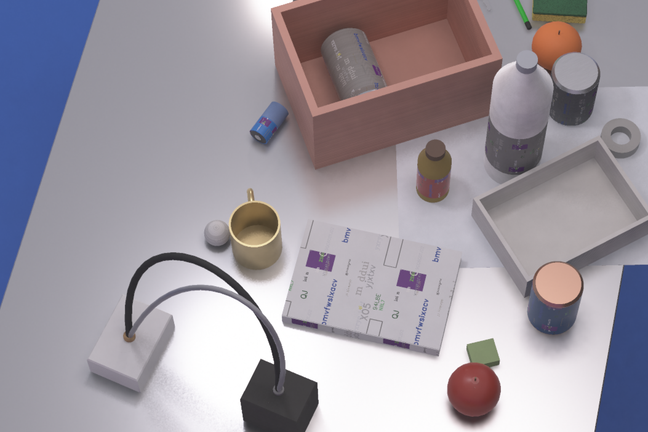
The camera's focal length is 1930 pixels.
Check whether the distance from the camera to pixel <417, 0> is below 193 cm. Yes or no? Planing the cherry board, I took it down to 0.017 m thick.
no

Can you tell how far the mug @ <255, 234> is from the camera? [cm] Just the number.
296

